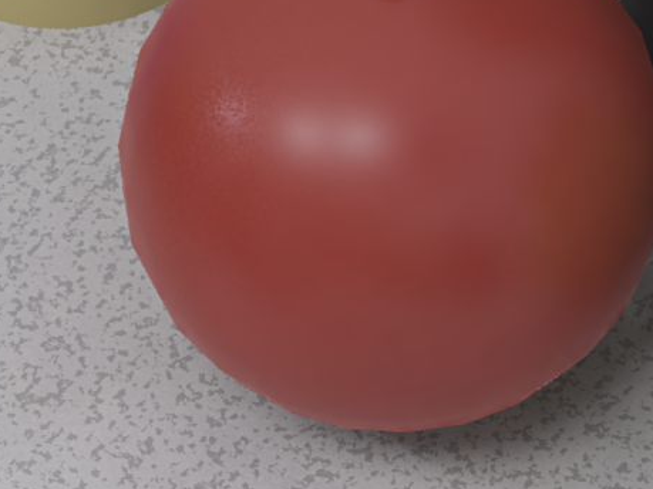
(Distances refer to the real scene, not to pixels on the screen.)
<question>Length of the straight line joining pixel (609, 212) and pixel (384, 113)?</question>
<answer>Around 3.3 centimeters.</answer>
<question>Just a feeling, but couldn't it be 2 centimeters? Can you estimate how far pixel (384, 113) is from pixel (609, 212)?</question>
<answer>Roughly 3.3 centimeters.</answer>
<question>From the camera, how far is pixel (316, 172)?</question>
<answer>Roughly 39.5 centimeters.</answer>
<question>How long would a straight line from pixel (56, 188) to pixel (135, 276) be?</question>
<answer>Roughly 2.1 centimeters.</answer>
